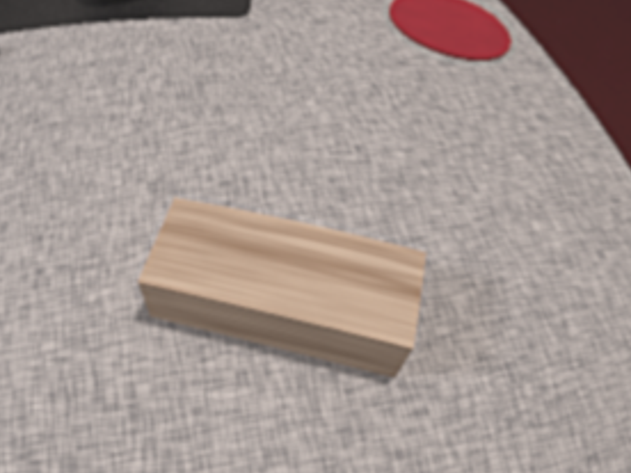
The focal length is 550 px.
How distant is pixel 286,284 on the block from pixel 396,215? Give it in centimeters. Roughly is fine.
10
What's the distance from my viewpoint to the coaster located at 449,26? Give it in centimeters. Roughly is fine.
43
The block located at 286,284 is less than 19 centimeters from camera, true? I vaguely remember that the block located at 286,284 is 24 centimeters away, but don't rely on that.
no
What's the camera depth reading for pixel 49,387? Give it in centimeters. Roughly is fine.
23
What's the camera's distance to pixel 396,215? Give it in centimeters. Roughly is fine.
30
